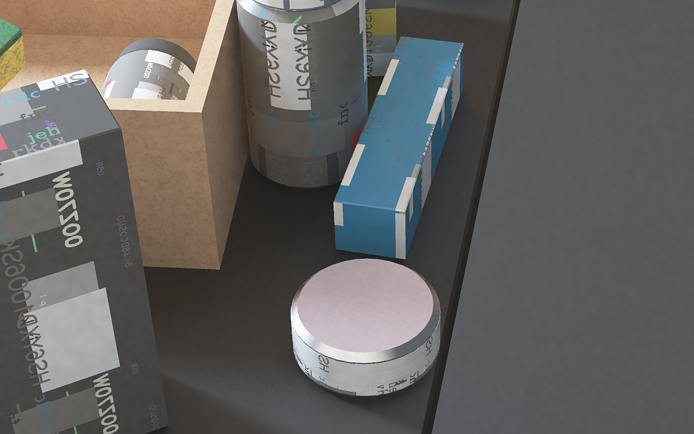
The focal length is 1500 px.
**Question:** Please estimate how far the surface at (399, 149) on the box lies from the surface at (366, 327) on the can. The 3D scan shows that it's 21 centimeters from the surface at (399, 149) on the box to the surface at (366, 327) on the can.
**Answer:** 21 centimeters

